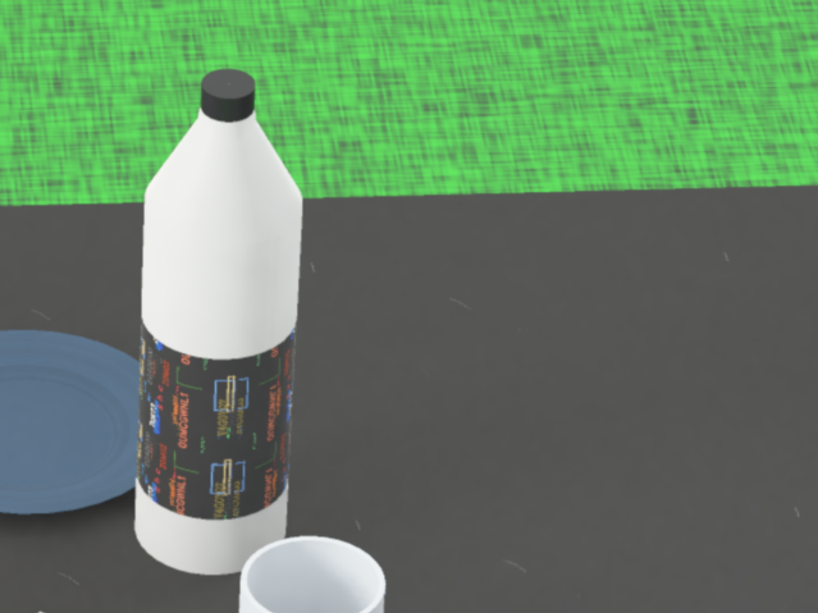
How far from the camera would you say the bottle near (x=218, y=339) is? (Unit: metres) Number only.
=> 3.09
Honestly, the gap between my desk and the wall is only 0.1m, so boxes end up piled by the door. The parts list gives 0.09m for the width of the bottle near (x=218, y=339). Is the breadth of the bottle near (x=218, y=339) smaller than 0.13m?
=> yes
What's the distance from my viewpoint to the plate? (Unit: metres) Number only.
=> 3.41
